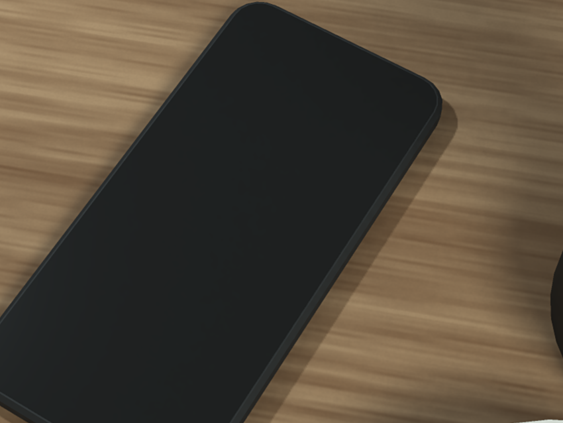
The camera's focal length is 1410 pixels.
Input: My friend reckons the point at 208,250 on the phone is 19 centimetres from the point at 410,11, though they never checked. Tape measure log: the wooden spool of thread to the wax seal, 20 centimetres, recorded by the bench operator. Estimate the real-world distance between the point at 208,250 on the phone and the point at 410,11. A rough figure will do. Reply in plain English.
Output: Close to 11 centimetres.
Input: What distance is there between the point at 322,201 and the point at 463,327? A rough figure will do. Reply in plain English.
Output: Straight line: 6 centimetres.
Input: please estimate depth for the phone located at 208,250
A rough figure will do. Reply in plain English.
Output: 41 centimetres, roughly.
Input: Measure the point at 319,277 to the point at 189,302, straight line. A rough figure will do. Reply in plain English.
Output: Just about 4 centimetres.
